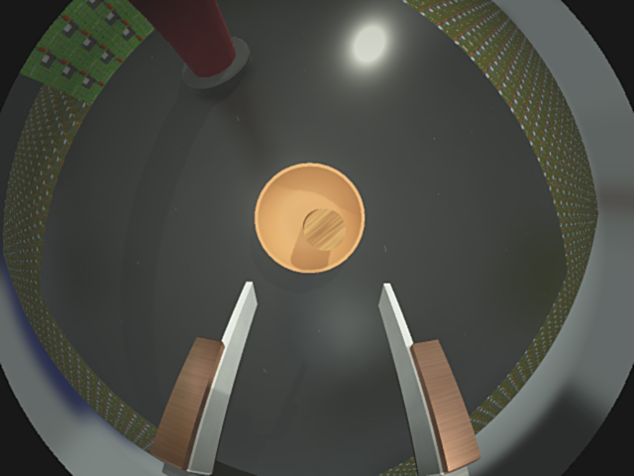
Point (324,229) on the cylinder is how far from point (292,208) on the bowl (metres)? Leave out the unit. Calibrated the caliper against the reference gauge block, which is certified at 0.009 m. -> 0.053
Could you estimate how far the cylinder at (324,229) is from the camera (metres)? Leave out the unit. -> 0.183
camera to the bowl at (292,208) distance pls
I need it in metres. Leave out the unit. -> 0.218
